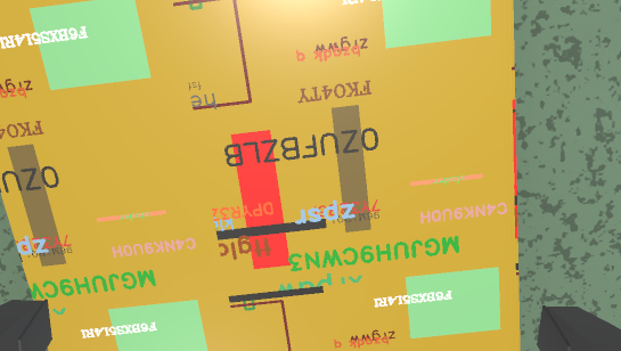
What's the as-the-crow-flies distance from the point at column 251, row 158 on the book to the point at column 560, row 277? roughly 9.6cm
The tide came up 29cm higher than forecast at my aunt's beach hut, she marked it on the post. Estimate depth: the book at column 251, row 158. The book at column 251, row 158 sits about 18cm away.
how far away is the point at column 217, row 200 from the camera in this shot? Estimated at 18.4cm.
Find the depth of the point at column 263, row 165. It's roughly 18.1cm from the lens.
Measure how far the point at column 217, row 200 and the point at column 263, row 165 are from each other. Roughly 1.5cm.
